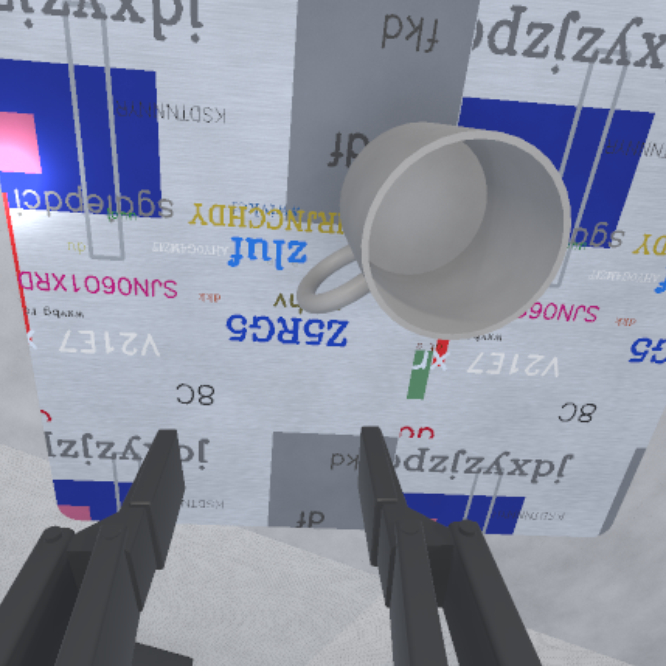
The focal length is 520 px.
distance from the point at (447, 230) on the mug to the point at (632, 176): 11 cm
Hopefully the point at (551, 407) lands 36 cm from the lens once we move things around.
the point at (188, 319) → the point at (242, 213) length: 7.6 cm
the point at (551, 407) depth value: 38.2 cm
